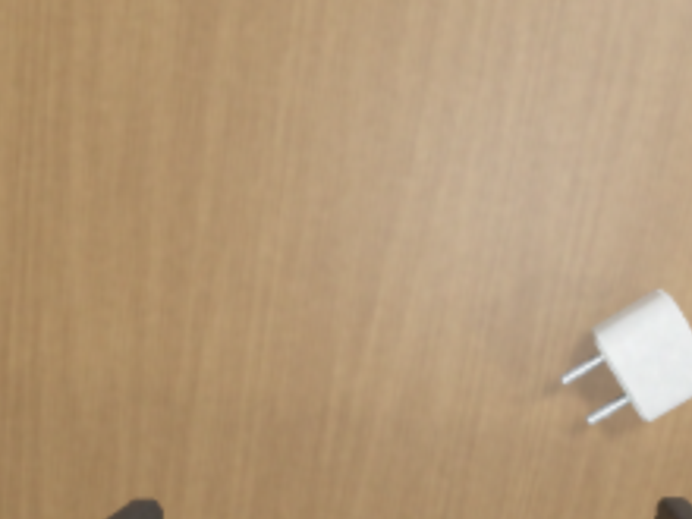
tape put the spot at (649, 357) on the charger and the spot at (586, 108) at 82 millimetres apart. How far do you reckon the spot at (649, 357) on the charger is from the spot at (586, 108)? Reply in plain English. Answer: It comes to 82 millimetres.
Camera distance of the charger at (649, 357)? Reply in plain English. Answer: Depth: 266 millimetres.
